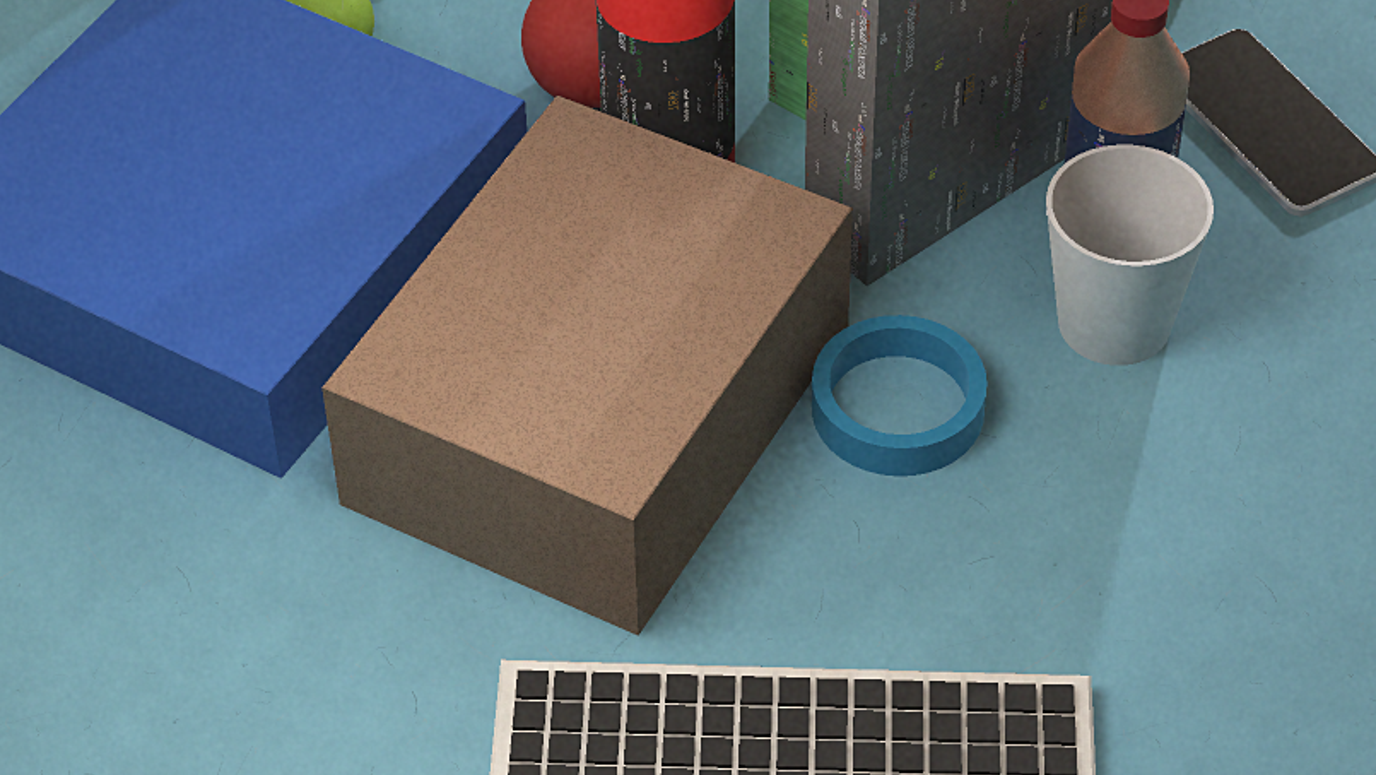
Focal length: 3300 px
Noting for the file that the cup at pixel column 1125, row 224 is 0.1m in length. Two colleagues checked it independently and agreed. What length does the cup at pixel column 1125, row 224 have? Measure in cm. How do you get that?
True size ≈ 10.0 cm, as given
Answer: 10.0 cm
